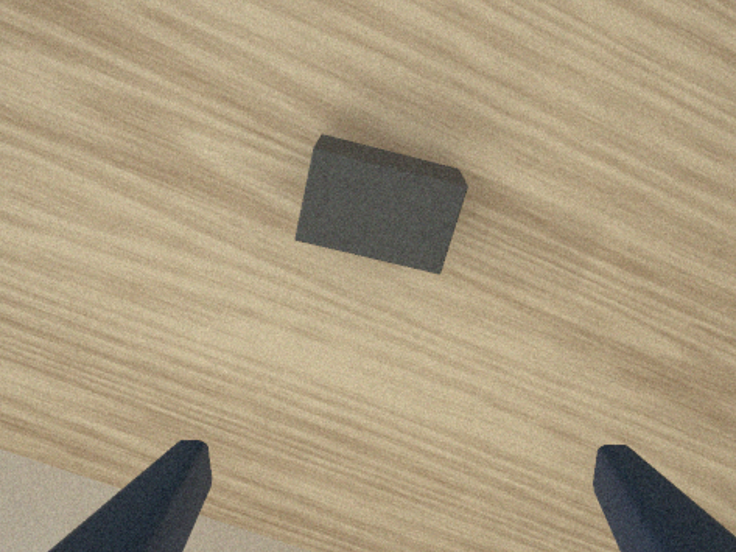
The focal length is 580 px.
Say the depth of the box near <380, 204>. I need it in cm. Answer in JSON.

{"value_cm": 28.2}

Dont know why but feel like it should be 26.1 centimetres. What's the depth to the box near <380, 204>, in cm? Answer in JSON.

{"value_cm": 28.2}

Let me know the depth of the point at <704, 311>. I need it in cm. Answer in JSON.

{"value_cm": 34.5}

